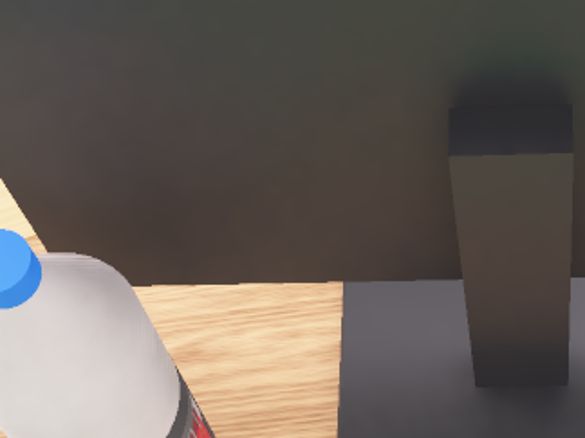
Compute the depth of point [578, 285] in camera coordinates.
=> Approx. 941 mm
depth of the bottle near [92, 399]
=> Approx. 703 mm
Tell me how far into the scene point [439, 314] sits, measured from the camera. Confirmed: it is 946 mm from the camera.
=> 946 mm
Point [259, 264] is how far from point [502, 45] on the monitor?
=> Approx. 242 mm
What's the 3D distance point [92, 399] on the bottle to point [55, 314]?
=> Approx. 48 mm
